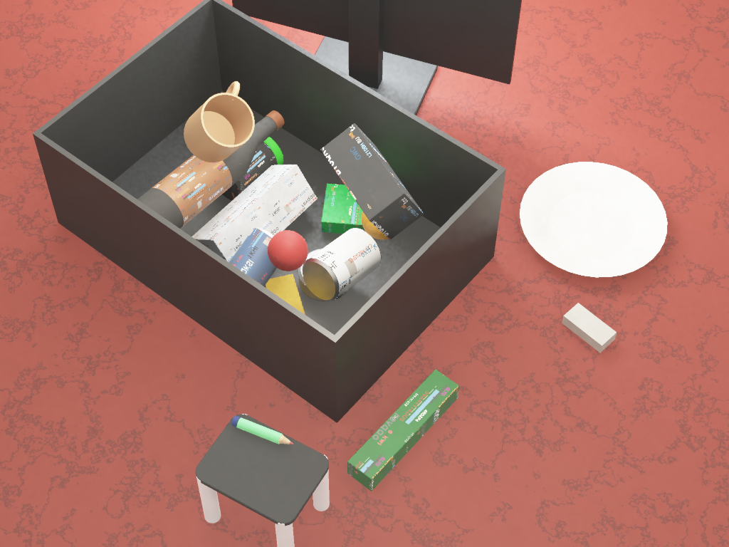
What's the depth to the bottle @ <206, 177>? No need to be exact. About 2.1 m
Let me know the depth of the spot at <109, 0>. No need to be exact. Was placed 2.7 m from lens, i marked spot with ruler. 2.7 m
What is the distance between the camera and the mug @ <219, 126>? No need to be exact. About 2.2 m
